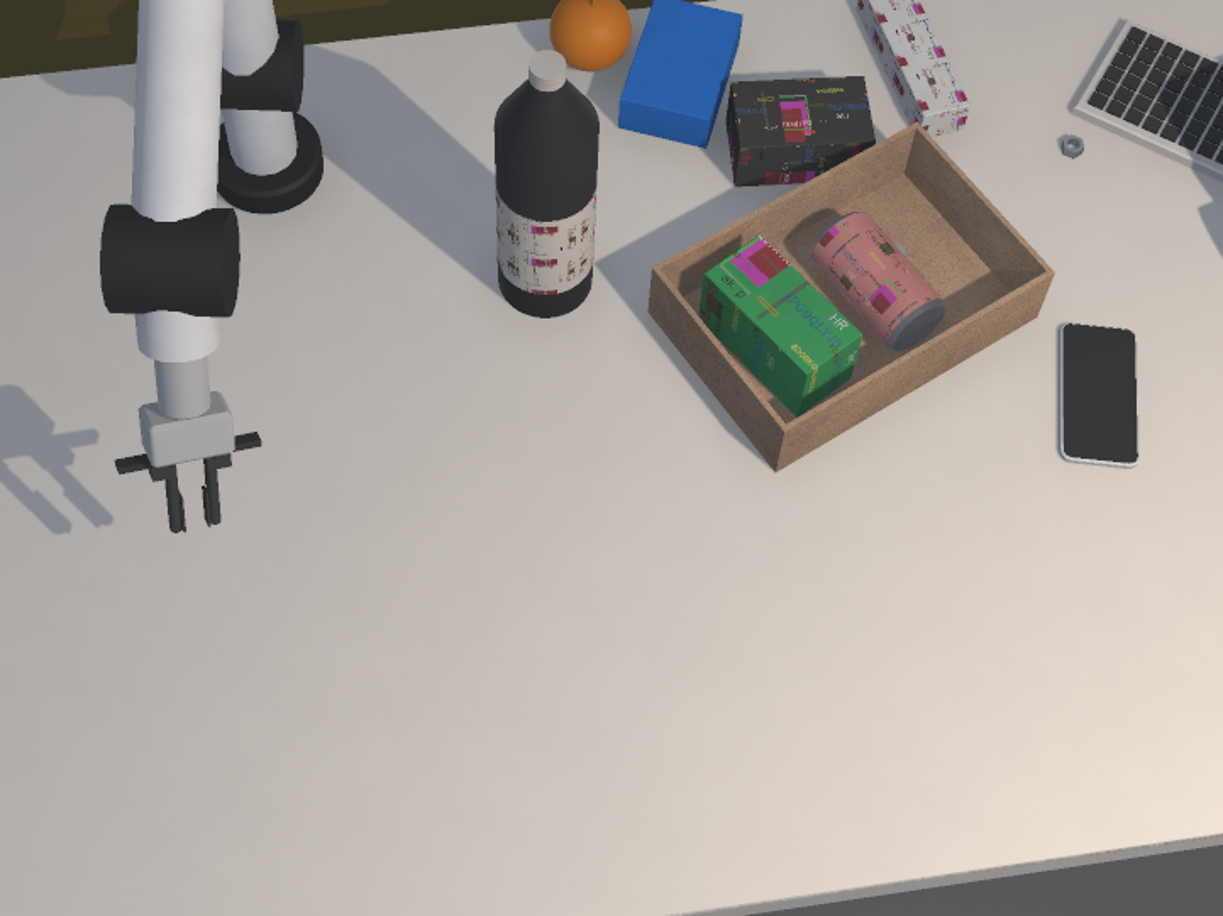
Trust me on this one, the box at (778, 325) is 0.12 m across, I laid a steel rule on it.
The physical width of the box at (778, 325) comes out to 0.12 m.
